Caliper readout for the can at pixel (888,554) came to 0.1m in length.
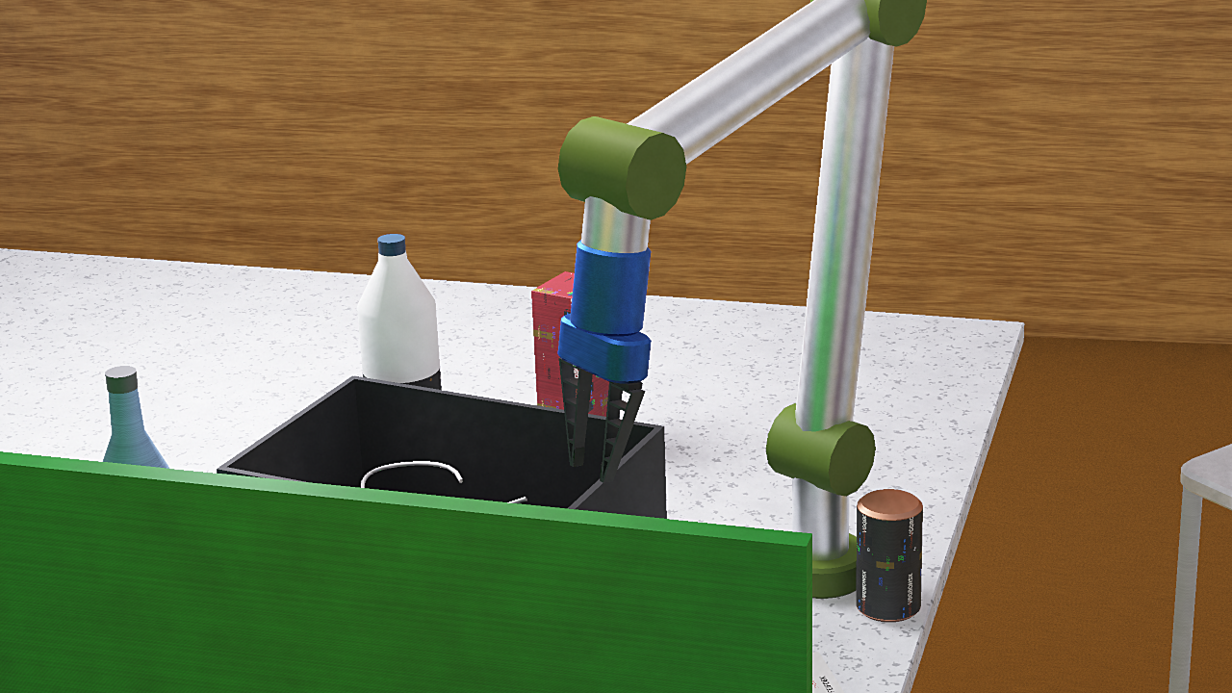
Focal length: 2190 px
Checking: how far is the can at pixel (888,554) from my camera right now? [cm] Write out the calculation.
Actual size = 10.0 cm (your figure)
Edge pixels: (888, 622), (890, 489)
Apparent size = √((890 - 888)² + (622 - 489)²) = 133 px
Depth = focal length · actual size / apparent size = 2190 · 10.0 / 133 = 164.7 cm
